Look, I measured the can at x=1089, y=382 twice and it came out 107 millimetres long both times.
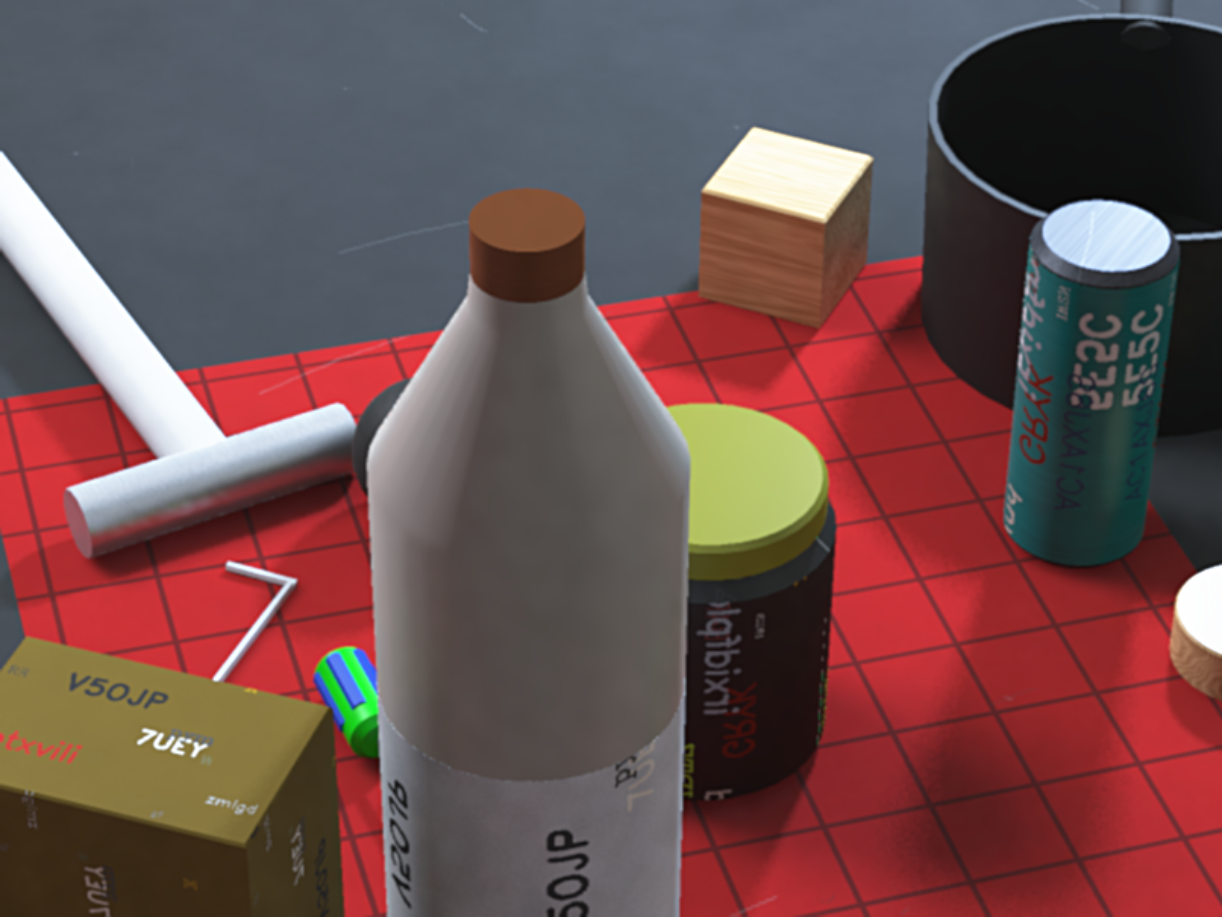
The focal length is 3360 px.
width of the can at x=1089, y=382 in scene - 40 millimetres
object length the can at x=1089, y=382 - 107 millimetres
